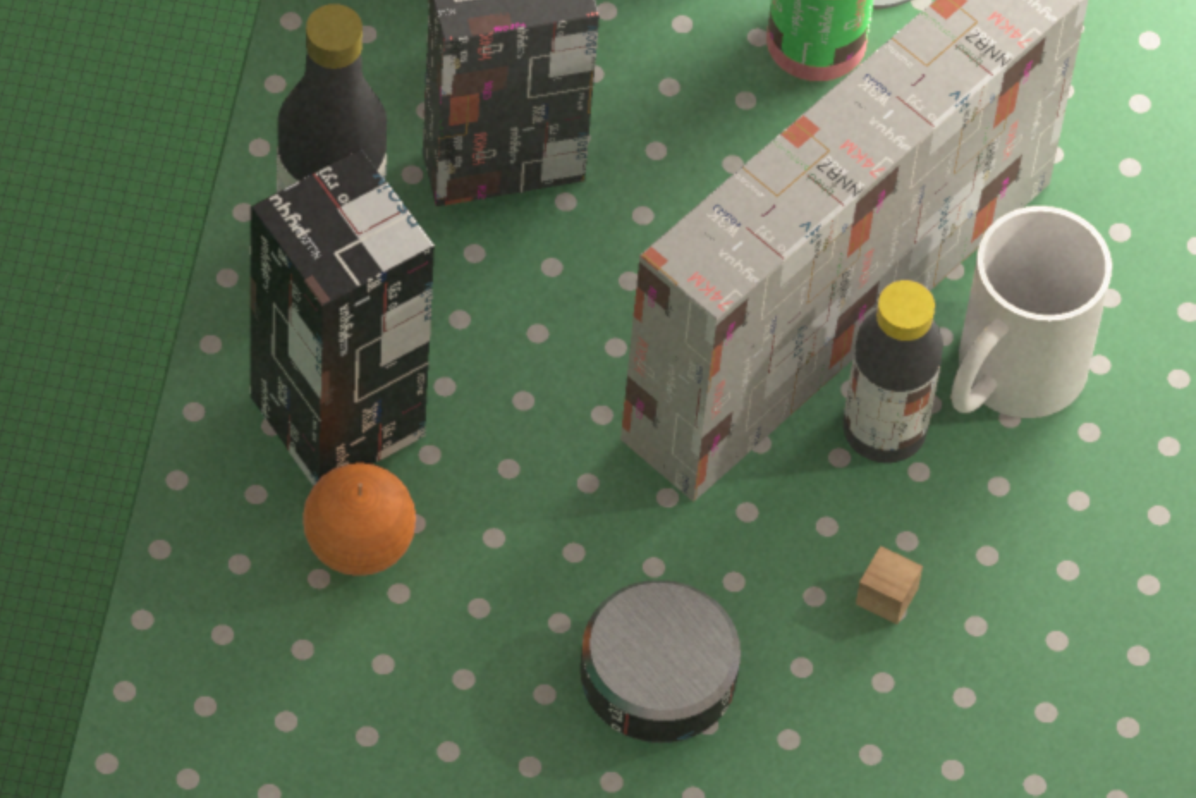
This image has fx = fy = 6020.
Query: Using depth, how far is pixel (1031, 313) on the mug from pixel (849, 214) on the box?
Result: 0.13 meters.
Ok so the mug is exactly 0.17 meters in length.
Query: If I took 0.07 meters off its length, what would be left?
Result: 0.1 meters.
